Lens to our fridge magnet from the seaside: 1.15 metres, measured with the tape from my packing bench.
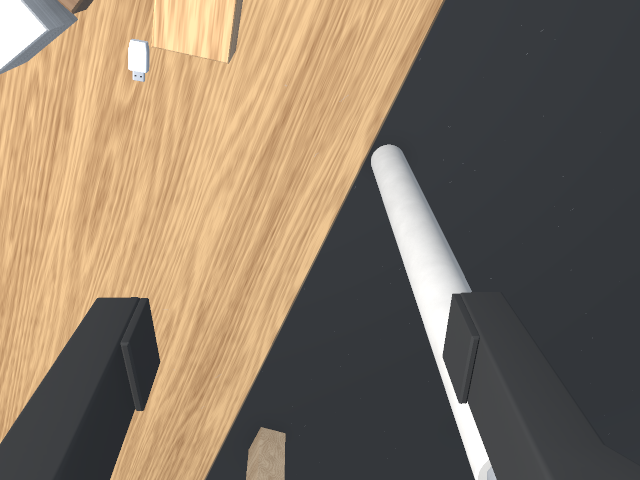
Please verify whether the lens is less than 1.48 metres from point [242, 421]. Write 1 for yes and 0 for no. 0
